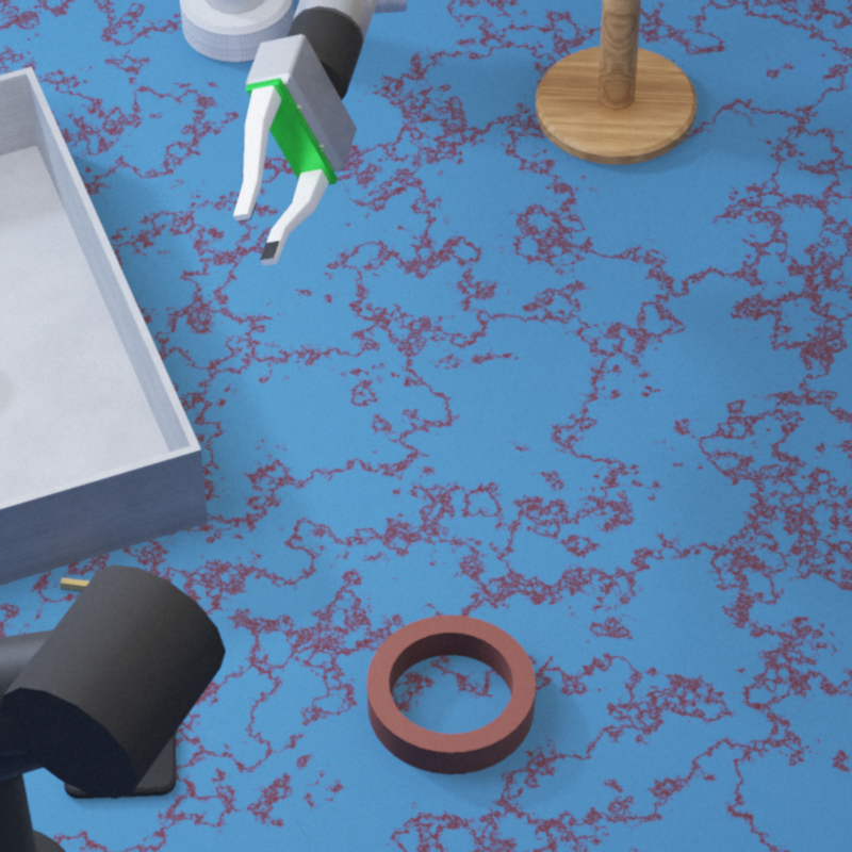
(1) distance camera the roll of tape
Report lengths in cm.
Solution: 187 cm
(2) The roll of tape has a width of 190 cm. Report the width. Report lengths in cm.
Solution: It looks closer to 10 cm, so I'd double-check that 190 cm.
